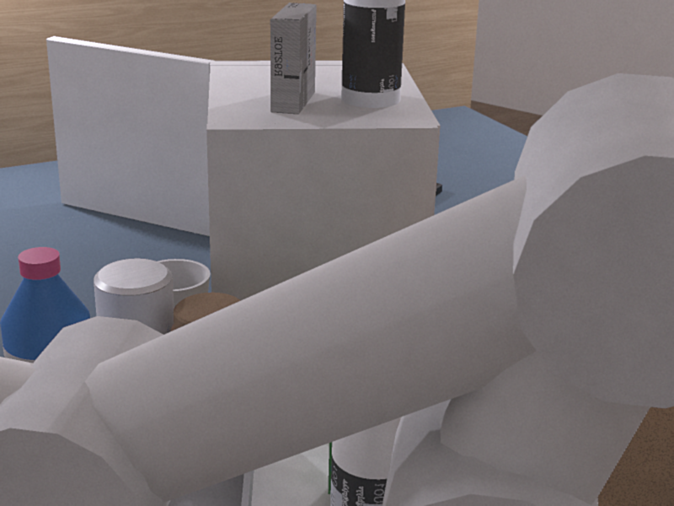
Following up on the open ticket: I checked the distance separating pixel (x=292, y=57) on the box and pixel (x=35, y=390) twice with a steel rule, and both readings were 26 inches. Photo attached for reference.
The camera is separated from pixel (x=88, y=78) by 63.1 inches.
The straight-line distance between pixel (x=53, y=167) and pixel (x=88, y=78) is 13 inches.
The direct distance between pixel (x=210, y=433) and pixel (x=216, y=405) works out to 0.8 inches.
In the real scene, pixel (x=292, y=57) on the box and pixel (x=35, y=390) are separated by 26 inches, point to point.
